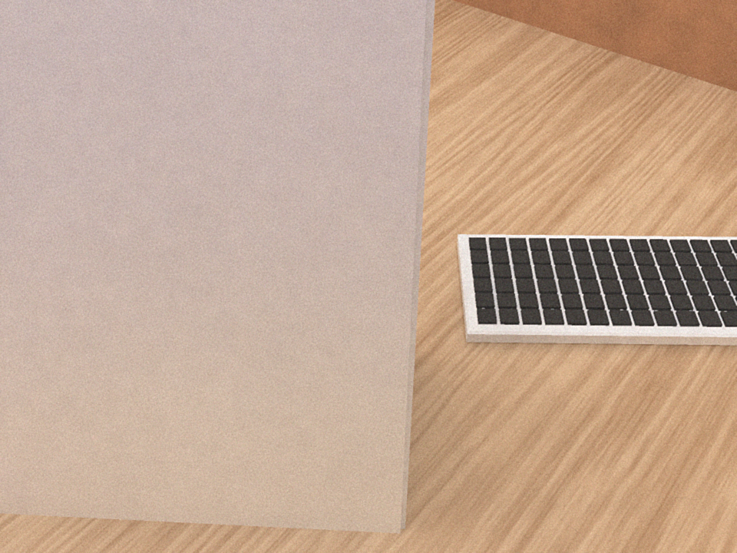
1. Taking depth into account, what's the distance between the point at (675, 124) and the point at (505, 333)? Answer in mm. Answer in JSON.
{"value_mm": 421}
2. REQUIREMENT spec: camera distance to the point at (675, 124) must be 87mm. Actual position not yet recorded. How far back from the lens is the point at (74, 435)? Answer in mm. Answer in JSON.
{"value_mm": 497}
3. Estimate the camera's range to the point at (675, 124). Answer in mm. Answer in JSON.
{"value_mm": 935}
